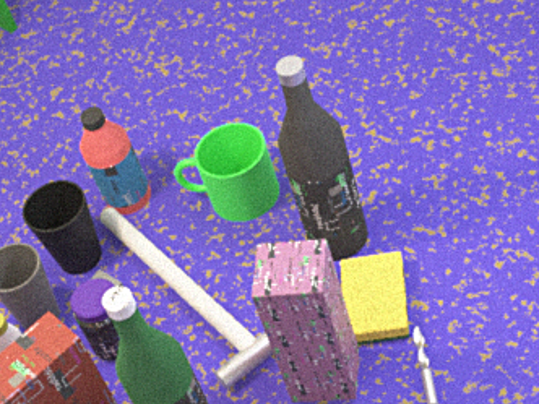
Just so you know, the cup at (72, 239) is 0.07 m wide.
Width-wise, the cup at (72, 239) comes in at 0.07 m.
